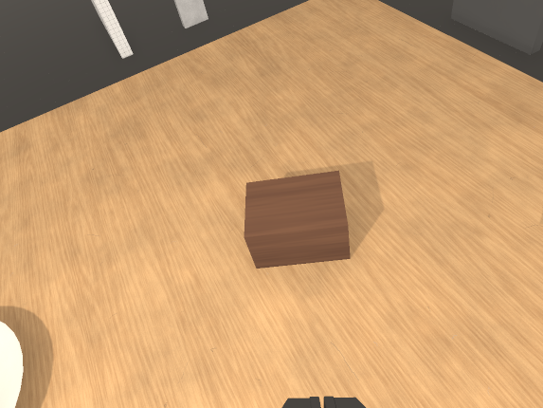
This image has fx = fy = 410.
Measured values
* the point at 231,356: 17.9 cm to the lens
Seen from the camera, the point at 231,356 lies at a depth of 17.9 cm.
